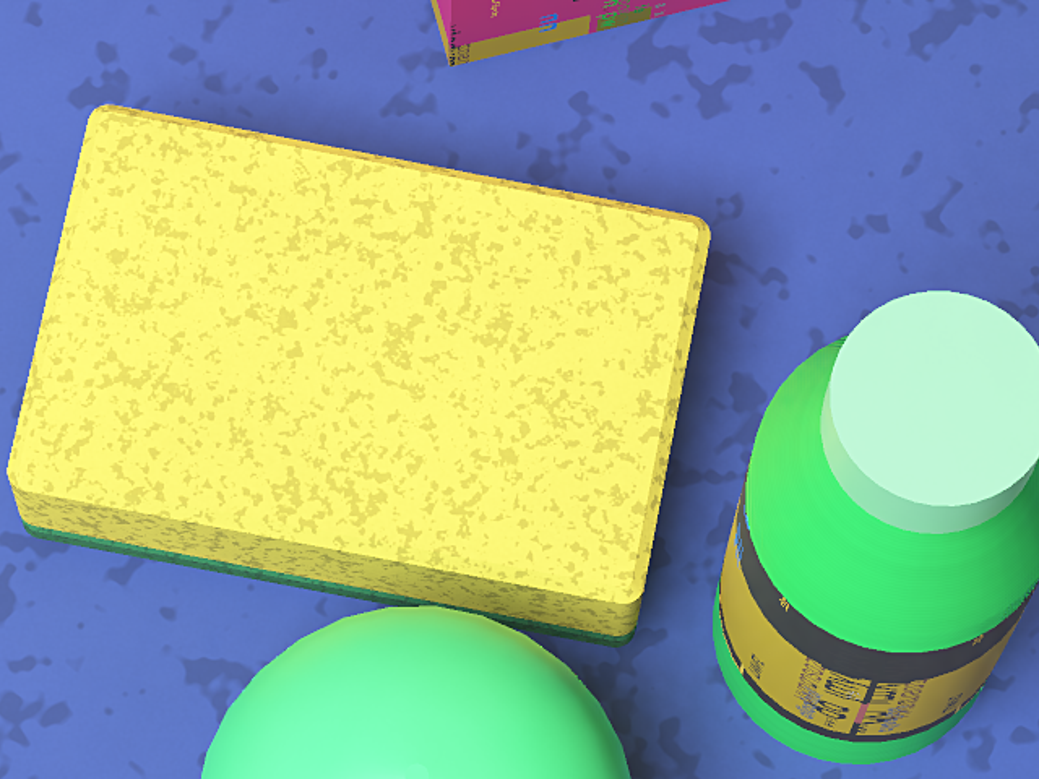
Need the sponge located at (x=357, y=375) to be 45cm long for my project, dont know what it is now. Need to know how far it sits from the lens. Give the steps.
True span ≈ 9.8 cm
Opposite edges: (42, 315), (672, 435)
Span in the image = √((672 − 42)² + (435 − 315)²) = 641 px
Focal length ≈ 4290 px
Depth = focal length × true span ÷ span in the image = 4290 × 9.8 ÷ 641 = 65.6 cm
